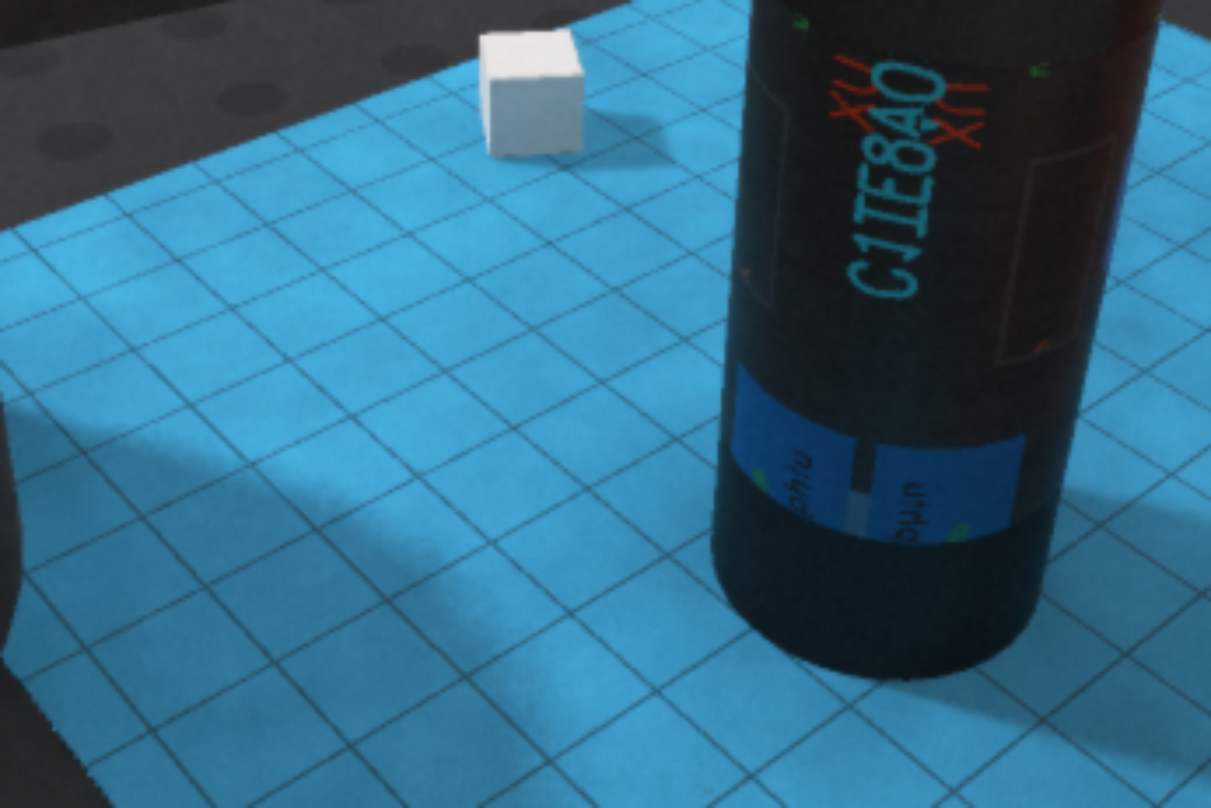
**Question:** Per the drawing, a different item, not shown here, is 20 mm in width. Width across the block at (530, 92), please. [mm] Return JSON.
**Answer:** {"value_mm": 30}

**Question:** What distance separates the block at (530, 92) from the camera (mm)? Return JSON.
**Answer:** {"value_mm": 554}

